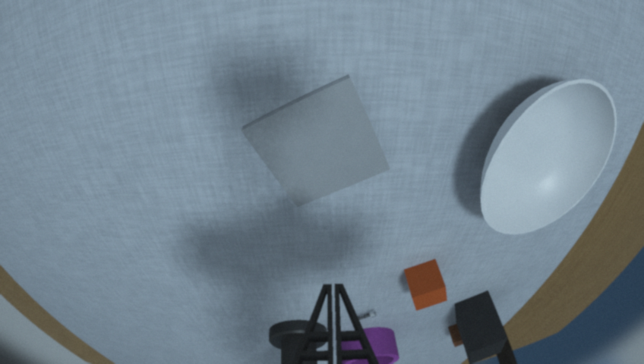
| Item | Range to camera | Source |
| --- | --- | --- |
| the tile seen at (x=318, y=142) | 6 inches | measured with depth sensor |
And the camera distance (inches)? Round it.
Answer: 6
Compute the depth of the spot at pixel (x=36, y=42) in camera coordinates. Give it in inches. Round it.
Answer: 4
